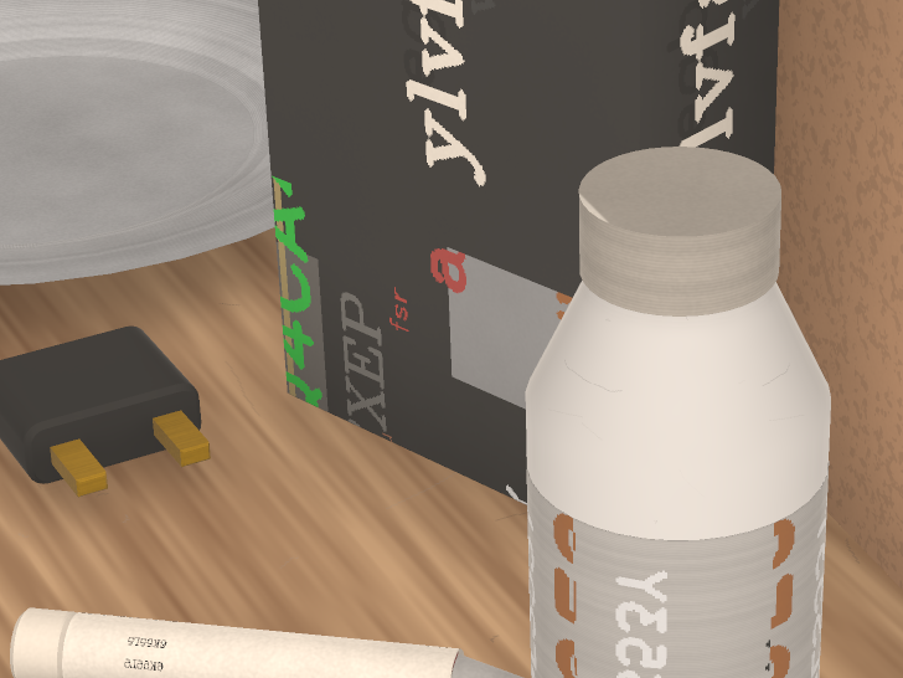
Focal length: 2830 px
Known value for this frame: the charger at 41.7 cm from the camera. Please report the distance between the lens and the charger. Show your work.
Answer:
Distance from the camera: about 41.7 cm (as stated)
Answer: 41.7 cm
